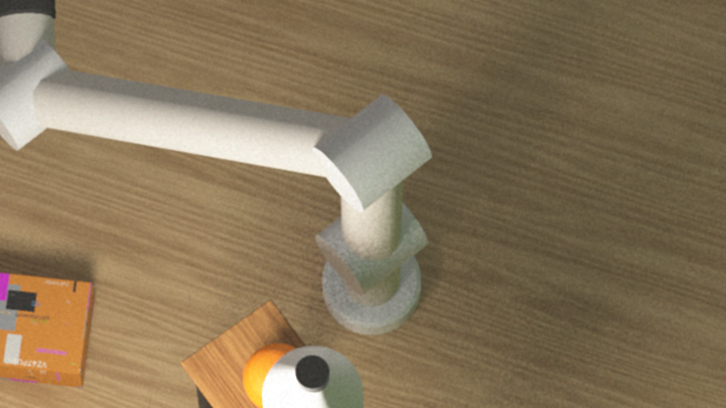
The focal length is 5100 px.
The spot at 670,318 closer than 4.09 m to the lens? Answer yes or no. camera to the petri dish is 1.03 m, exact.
no
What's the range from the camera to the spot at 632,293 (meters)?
5.02 m
